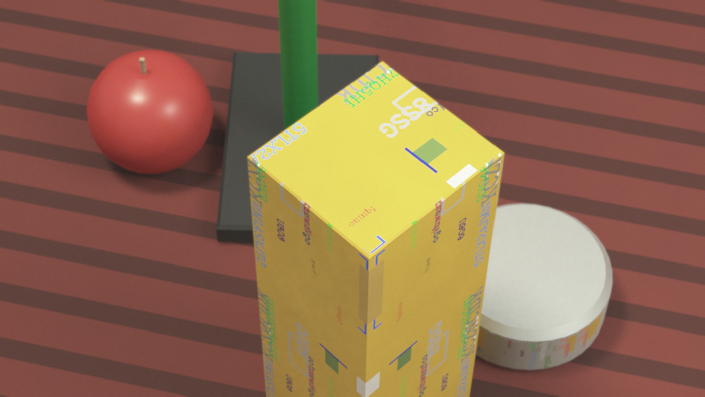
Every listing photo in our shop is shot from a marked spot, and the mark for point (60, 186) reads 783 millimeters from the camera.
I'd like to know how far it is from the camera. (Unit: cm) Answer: You said it's 78.3 cm.
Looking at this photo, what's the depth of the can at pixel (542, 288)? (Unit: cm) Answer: The depth is 70.1 cm.
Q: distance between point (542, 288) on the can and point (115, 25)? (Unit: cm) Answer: Straight line: 32.4 cm.
